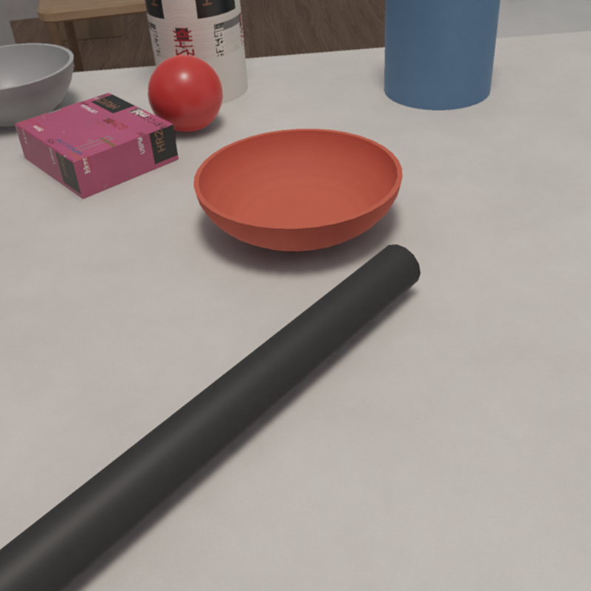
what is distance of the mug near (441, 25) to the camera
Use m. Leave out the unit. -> 0.524
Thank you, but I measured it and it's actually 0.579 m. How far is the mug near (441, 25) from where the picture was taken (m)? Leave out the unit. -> 0.579
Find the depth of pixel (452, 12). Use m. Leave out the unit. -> 0.572
